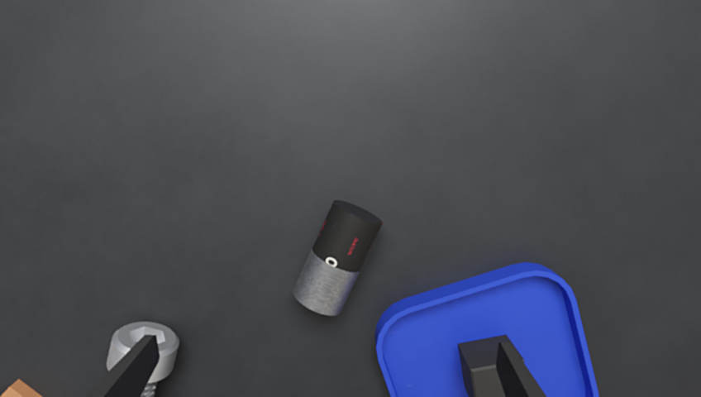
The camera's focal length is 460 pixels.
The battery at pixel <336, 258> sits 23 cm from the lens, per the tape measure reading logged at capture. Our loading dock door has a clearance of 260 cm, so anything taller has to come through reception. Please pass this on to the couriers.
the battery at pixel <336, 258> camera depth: 23 cm.
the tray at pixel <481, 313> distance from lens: 26 cm.
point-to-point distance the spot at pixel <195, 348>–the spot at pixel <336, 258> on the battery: 11 cm.
